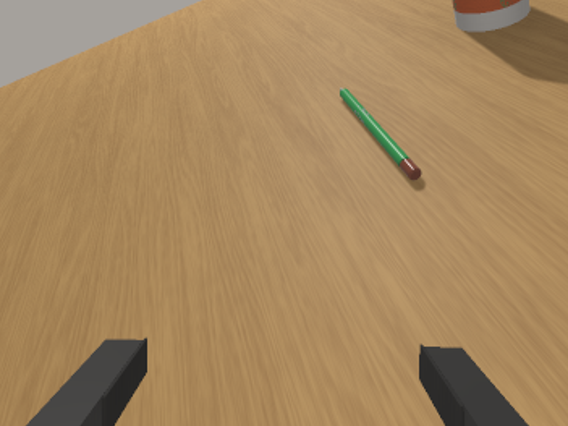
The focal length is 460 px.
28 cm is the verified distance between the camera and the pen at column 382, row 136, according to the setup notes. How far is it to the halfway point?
14 cm.

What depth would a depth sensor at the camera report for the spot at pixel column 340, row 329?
20 cm.

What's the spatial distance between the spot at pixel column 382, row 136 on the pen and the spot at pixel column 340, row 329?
12.9 cm.

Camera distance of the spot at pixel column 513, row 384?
16.2 cm.

